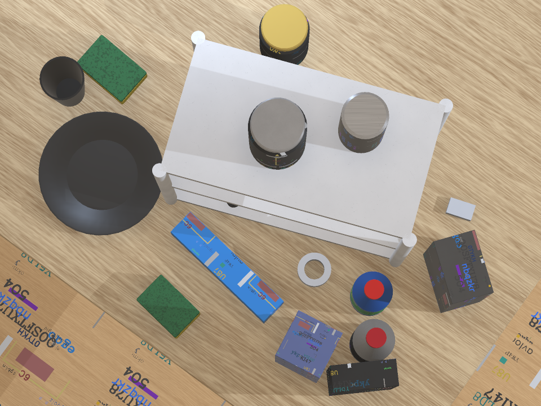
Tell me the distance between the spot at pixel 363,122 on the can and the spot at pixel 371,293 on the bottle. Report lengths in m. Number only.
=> 0.35
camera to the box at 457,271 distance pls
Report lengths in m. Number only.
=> 2.52
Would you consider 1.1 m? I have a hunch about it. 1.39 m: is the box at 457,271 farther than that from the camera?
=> Yes.
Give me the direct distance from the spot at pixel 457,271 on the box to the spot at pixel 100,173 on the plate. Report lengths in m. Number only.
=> 0.61
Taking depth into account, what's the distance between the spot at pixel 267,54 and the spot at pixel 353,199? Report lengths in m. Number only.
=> 0.36
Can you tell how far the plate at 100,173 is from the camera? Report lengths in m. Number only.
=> 2.71
